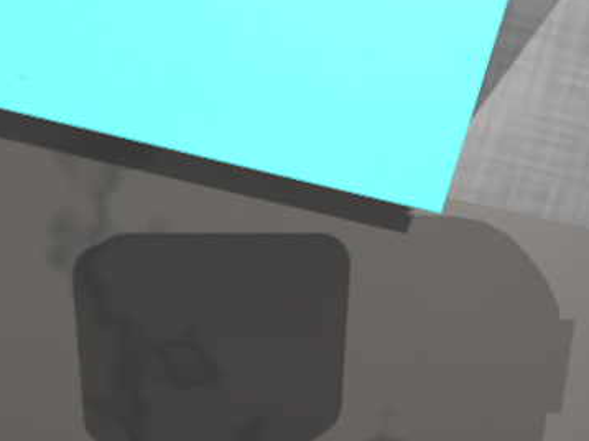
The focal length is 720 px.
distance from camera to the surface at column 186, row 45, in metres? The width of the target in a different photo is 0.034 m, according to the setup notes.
0.084 m.
